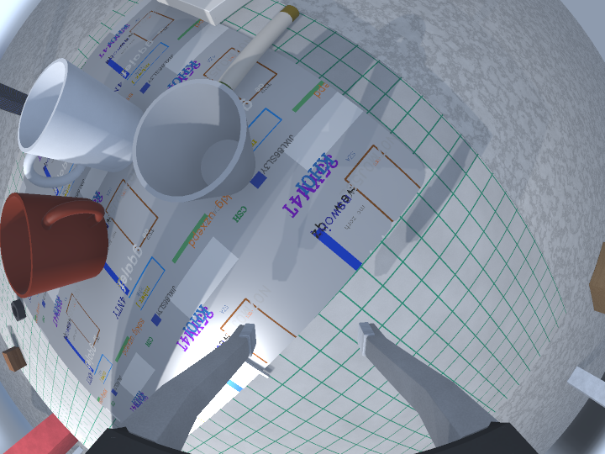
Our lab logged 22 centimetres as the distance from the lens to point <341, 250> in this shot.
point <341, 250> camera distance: 22 centimetres
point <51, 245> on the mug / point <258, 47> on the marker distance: 27.4 centimetres
